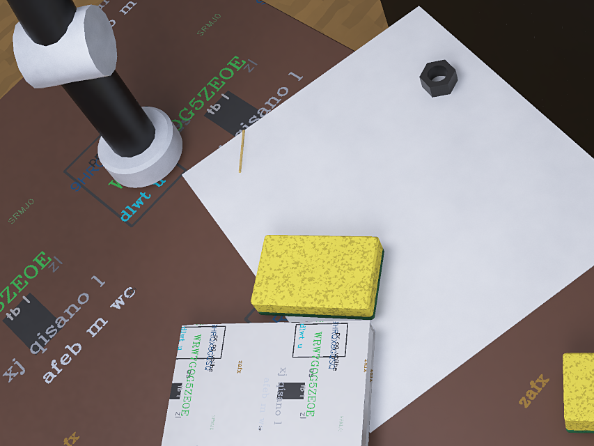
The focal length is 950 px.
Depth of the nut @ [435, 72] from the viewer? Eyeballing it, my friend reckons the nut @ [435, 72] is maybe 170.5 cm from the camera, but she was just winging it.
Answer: 97.8 cm from the camera.
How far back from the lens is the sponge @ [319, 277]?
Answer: About 87.4 cm from the camera.
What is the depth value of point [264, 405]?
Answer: 82.8 cm or so.
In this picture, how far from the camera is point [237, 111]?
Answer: Somewhere near 103.9 cm.
